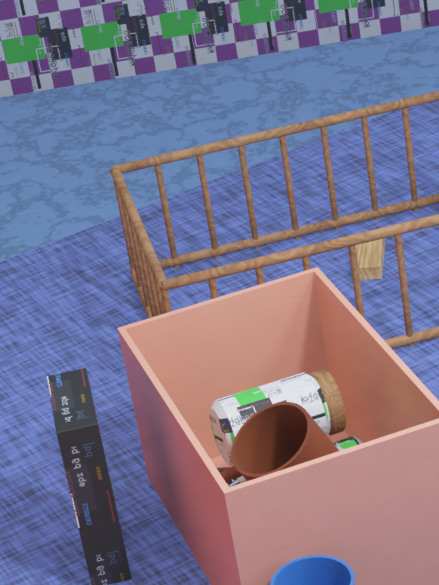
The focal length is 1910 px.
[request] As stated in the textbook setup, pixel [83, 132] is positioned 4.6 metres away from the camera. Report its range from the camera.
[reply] The answer is 4.6 metres.
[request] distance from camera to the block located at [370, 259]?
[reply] The depth is 2.18 metres.
